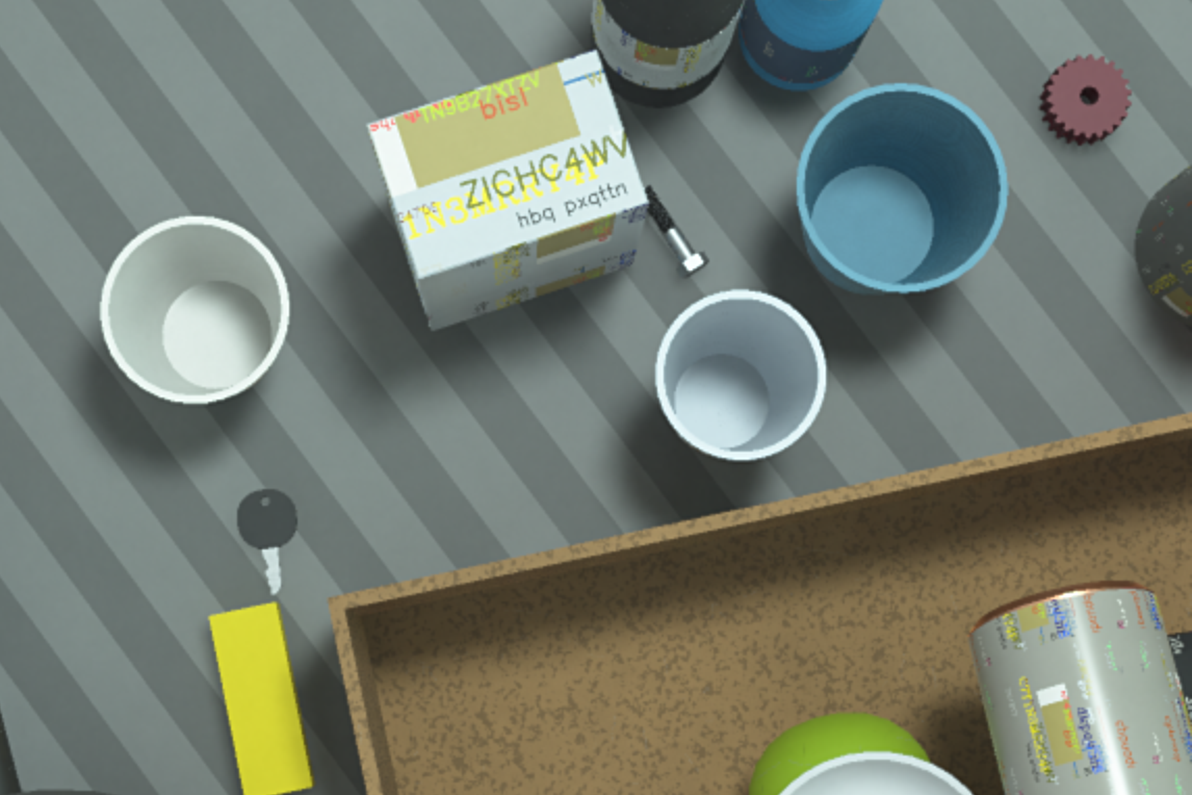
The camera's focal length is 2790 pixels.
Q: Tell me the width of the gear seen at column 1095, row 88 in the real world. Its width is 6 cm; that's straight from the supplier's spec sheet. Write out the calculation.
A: True size ≈ 6.0 cm (given)
No estimate is needed, so the answer is 6.0 cm.
